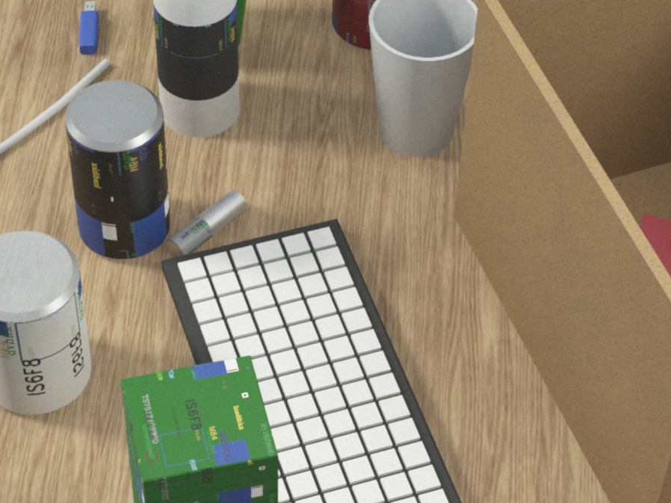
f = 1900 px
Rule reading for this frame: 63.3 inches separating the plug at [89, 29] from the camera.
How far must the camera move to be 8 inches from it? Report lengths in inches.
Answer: 55.3 inches.
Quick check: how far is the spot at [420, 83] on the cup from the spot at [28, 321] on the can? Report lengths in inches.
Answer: 14.6 inches.
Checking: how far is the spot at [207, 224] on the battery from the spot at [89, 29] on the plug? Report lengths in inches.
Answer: 9.7 inches.
